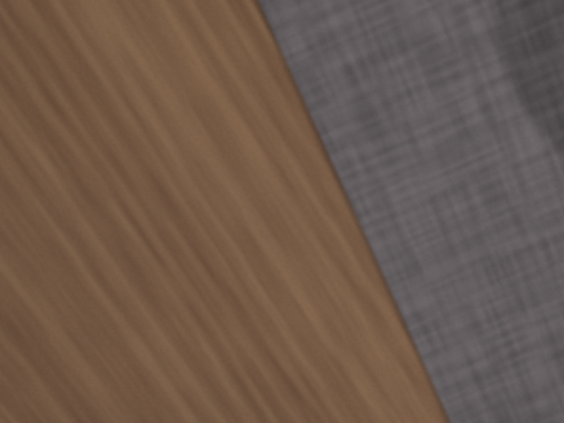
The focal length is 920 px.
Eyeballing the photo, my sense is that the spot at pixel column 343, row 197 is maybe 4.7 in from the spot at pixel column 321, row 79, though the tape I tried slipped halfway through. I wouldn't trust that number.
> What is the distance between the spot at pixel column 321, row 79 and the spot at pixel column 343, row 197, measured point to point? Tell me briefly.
Somewhere around 1.6 in.
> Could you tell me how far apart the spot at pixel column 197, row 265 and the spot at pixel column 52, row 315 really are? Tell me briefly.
Just about 2.1 in.
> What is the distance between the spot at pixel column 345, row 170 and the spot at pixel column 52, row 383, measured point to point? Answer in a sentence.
I get 5.1 in.
